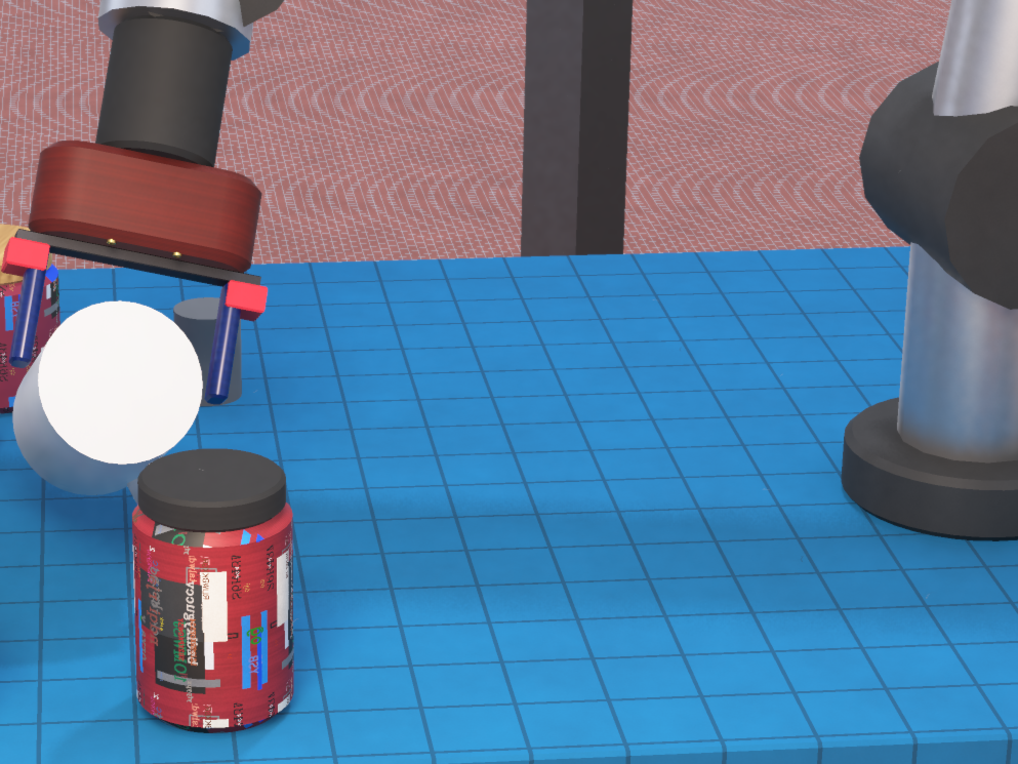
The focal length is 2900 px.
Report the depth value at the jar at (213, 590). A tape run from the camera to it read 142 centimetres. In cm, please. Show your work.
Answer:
Depth = 142.0 cm (your figure)
Answer: 142.0 cm
